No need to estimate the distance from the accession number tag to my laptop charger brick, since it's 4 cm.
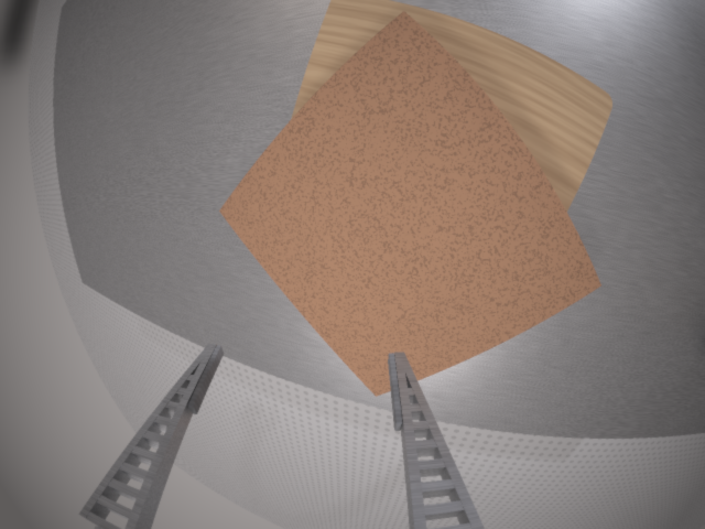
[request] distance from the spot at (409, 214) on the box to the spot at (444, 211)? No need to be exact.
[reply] Approx. 3 cm
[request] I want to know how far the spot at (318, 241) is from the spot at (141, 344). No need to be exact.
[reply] Approx. 251 cm
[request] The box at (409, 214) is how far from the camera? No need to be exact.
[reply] Approx. 22 cm
